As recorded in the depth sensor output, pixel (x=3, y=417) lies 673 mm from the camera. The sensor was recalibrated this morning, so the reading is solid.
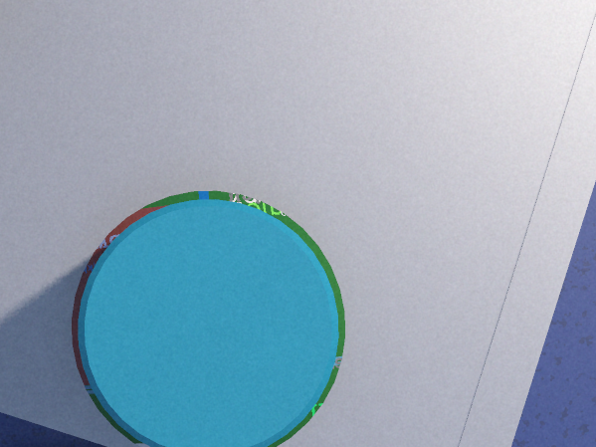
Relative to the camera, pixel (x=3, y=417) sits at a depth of 673 mm.
